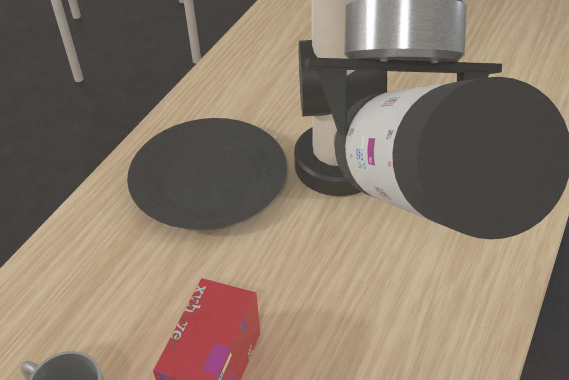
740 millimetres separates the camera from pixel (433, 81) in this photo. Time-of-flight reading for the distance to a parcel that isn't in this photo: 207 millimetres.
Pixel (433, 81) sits 740 millimetres from the camera.
